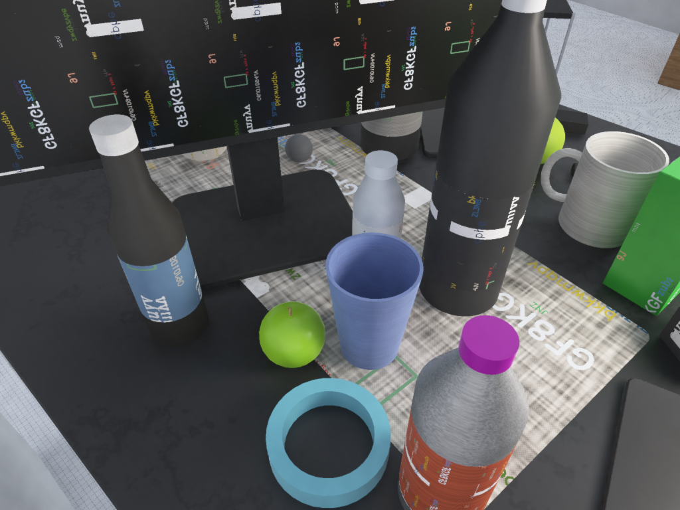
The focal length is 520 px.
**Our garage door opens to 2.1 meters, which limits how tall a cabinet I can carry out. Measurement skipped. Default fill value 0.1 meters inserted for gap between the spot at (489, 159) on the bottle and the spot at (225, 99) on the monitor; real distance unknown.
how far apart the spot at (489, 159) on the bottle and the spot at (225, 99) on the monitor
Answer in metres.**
roughly 0.269 meters

